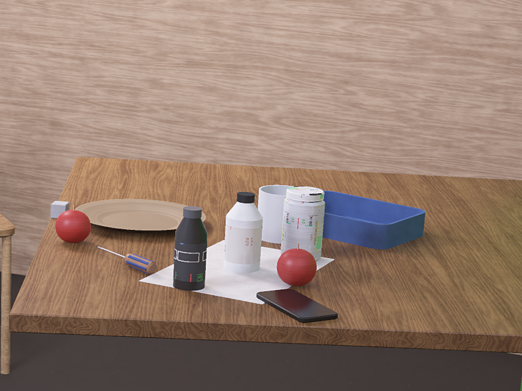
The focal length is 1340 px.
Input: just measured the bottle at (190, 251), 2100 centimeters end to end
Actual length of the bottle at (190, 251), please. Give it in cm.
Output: Roughly 13 centimeters. The 2100 centimeters figure must have the wrong number or unit.
